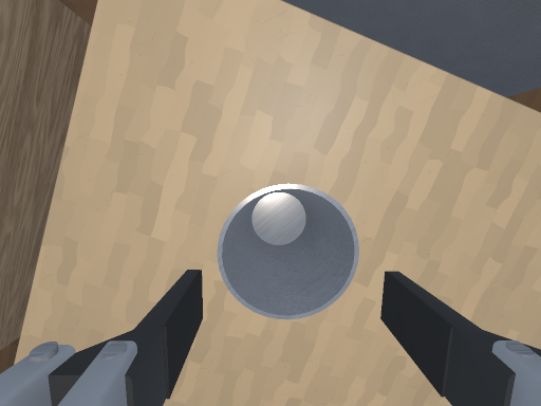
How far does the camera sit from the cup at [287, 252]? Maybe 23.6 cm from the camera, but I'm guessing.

23.2 cm

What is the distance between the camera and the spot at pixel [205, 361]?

27.3 cm

